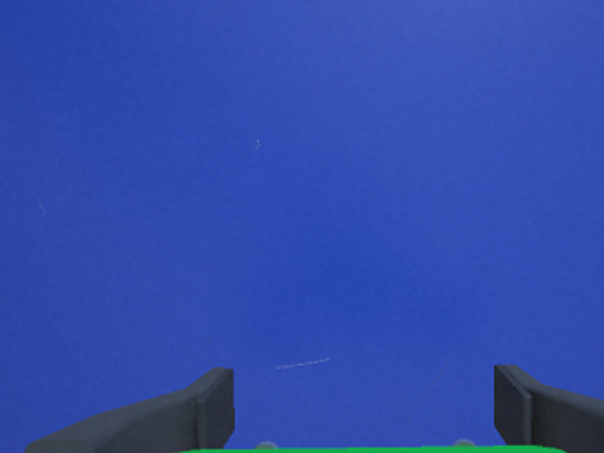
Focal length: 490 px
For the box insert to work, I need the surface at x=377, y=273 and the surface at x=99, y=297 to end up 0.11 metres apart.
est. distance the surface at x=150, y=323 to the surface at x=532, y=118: 0.158 metres
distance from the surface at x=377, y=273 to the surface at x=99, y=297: 0.101 metres
